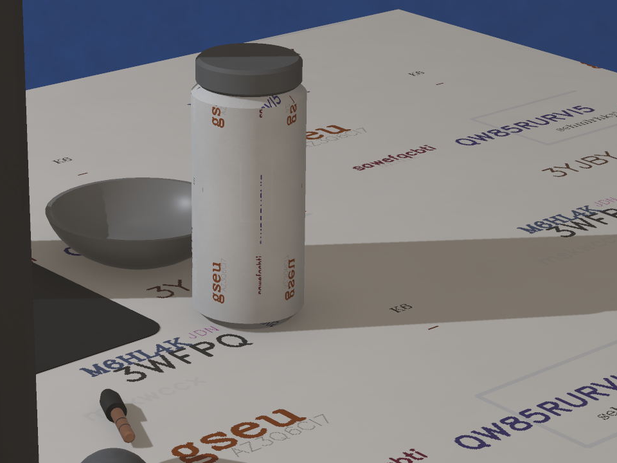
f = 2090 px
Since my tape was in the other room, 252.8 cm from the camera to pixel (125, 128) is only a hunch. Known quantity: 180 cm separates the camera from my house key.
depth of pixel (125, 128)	152 cm
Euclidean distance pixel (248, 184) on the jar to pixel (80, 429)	17.3 cm
